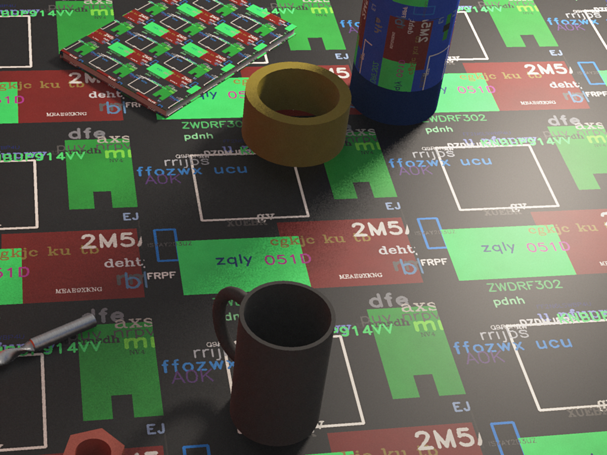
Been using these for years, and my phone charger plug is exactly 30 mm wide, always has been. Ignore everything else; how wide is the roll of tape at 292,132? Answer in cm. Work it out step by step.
Distance from the camera ≈ 117.0 cm
Edge pixels: (243, 108), (348, 120)
Size in pixels = √((348 − 243)² + (120 − 108)²) = 106 px
Focal length ≈ 1290 px
Real size = distance from the camera × size in pixels / focal length = 117.0 × 106 / 1290 = 9.6 cm
